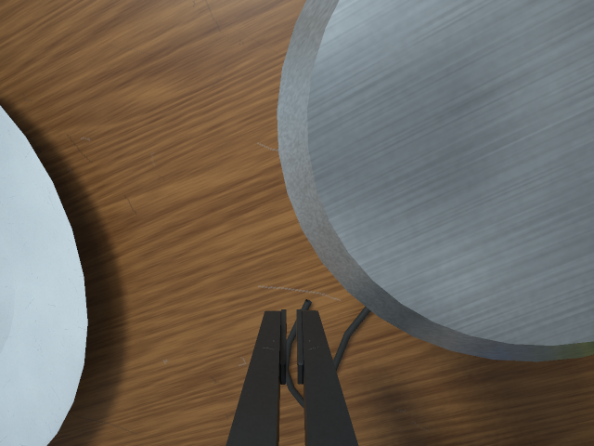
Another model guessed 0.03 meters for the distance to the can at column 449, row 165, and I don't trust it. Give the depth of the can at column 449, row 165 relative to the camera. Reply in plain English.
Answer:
0.04 meters.
